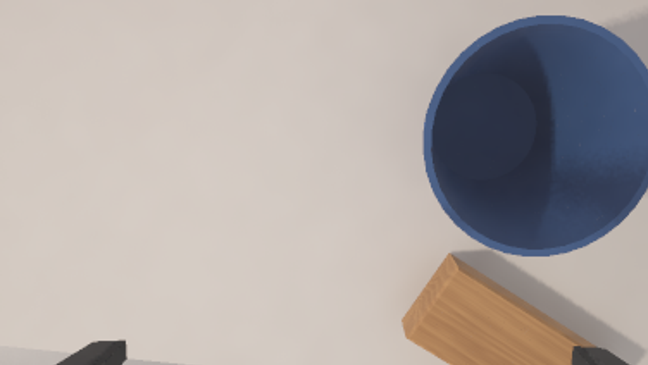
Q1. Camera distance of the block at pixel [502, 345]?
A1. 0.268 meters

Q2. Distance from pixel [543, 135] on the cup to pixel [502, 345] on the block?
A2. 0.112 meters

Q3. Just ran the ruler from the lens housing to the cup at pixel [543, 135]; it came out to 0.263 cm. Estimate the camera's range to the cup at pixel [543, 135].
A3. I think there's been a mix-up: it looks like 0.263 meters, not 0.263 cm.

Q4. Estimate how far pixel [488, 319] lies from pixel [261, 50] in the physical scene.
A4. 0.183 meters

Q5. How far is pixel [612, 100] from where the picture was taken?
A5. 0.204 meters

